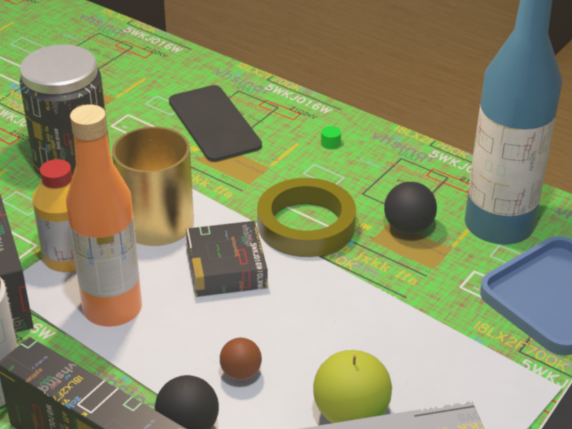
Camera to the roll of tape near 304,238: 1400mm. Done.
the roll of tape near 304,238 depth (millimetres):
1400
